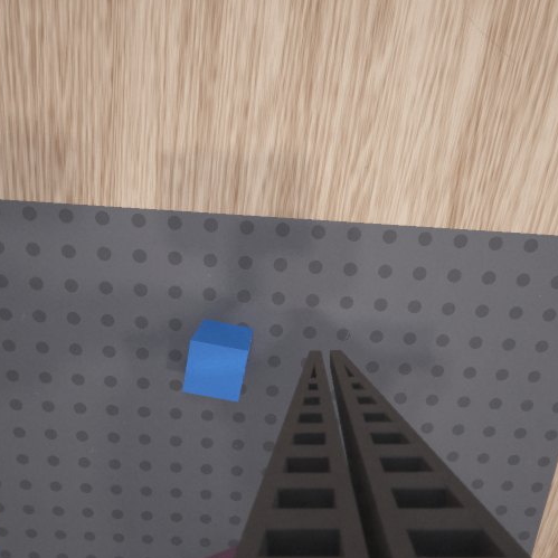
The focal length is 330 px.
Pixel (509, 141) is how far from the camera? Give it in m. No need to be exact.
0.17
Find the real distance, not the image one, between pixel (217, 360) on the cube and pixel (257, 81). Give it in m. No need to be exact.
0.15
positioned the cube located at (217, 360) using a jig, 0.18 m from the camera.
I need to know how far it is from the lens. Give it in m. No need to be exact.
0.18
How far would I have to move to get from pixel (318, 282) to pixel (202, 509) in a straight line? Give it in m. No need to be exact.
0.19
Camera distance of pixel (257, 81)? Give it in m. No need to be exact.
0.17
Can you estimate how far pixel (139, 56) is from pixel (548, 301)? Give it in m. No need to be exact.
0.28
